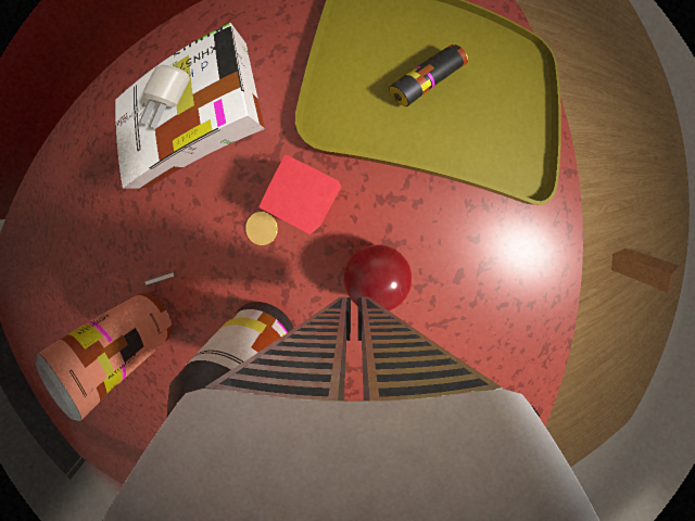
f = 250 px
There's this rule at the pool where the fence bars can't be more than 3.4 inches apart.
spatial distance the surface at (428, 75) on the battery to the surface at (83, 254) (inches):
15.3
